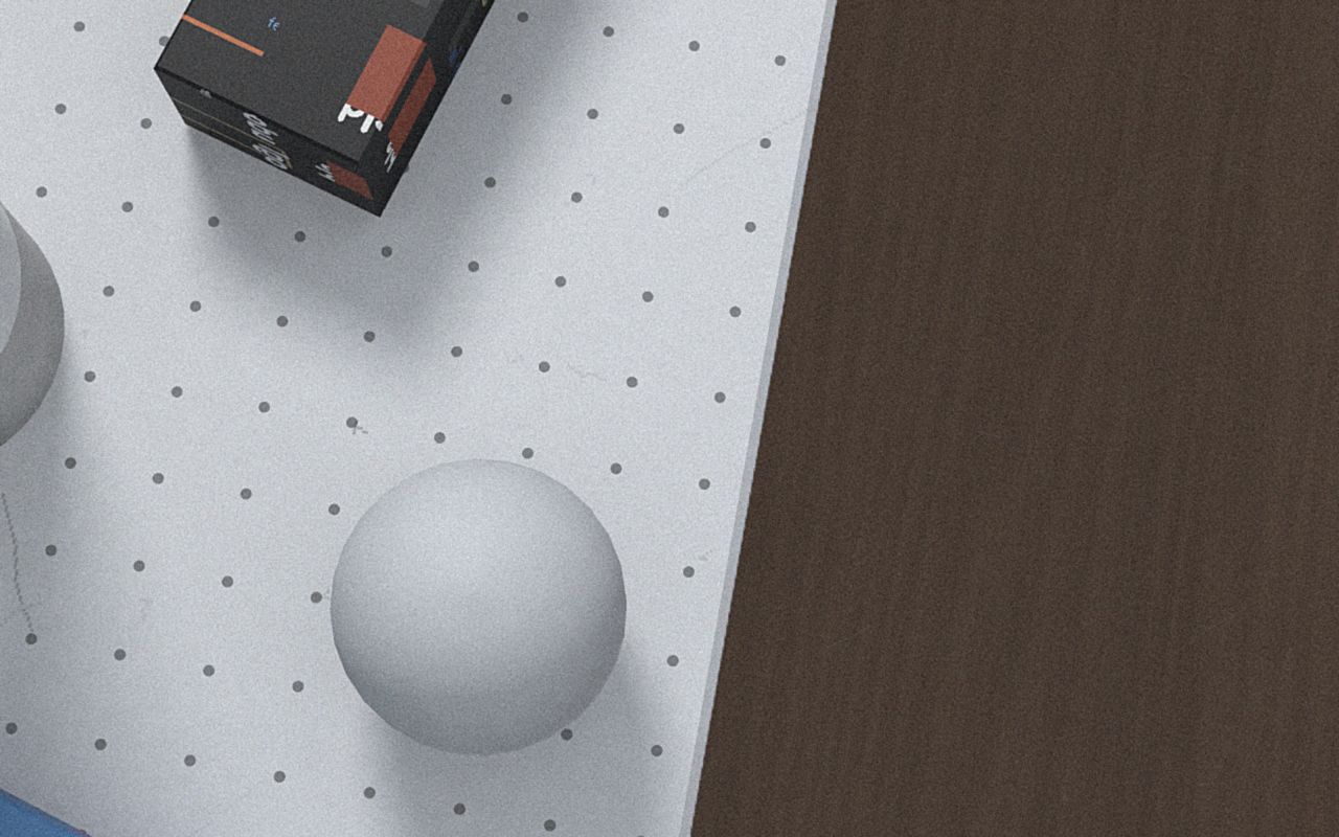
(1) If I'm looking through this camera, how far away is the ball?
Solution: 0.525 metres
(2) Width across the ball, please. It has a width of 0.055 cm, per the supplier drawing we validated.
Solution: About 0.055 metres, going by the photo. Is 0.055 cm a typo?
